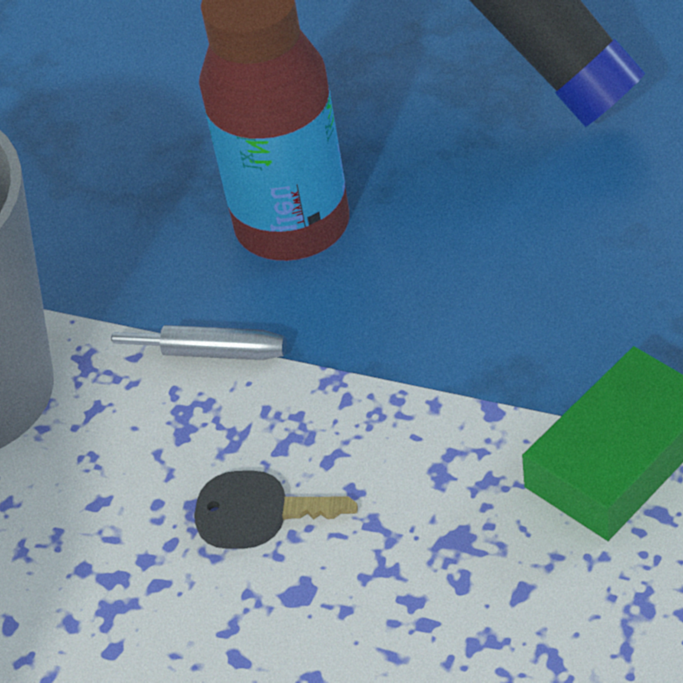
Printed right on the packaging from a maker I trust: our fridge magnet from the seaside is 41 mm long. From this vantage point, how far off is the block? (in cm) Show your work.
Physical size ≈ 5.9 cm
Edges: (556, 507), (682, 375)
Apparent size = √((682 − 556)² + (507 − 375)²) = 182 px
Focal length ≈ 1750 px
Depth = focal length × physical size ÷ apparent size = 1750 × 5.9 ÷ 182 = 56.7 cm
